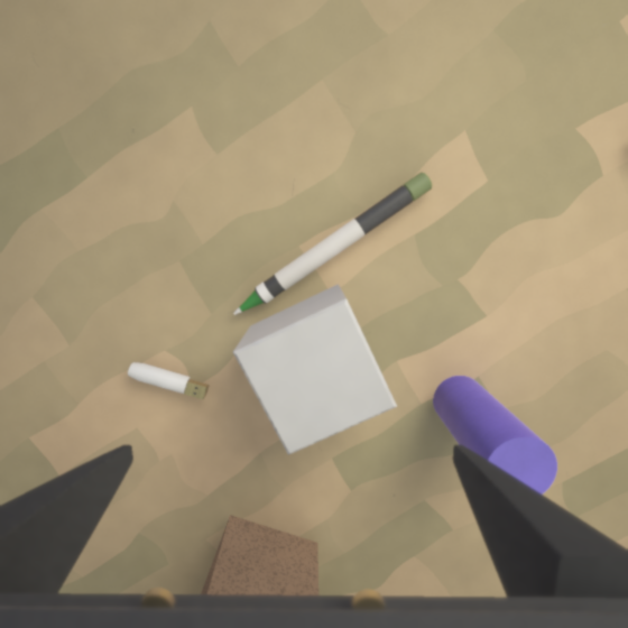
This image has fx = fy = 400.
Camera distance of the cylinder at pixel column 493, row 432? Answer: roughly 17.9 centimeters
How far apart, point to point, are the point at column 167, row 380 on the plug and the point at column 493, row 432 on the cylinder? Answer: roughly 17.4 centimeters
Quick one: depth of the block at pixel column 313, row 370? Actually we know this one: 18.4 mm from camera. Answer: Roughly 18.4 centimeters. The 18.4 mm figure must have the wrong number or unit.
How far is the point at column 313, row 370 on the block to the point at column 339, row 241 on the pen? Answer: roughly 7.5 centimeters
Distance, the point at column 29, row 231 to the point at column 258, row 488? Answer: roughly 20.3 centimeters
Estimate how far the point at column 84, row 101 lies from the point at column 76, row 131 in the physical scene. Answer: roughly 1.6 centimeters
